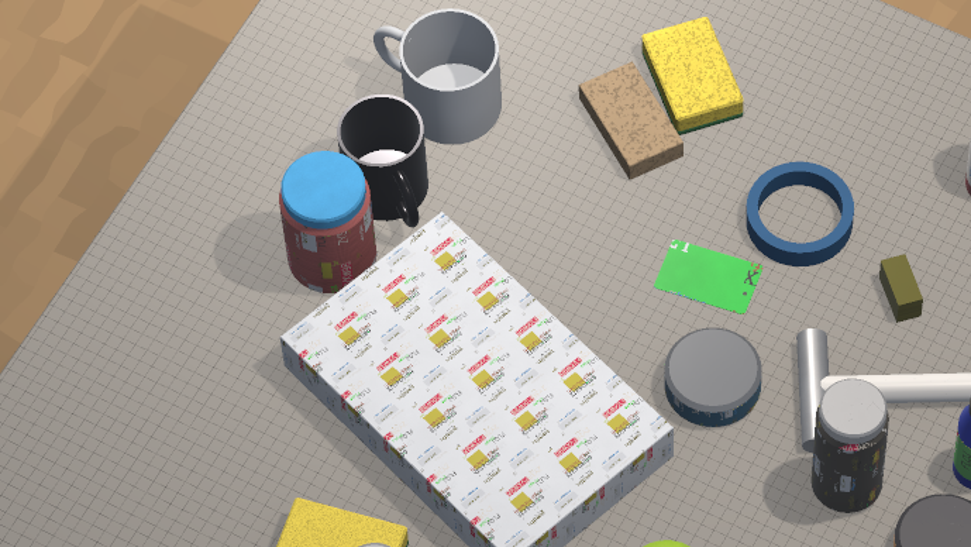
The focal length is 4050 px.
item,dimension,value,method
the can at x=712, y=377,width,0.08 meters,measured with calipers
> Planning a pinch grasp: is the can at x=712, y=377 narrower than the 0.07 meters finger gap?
nope
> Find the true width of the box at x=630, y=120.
0.06 meters
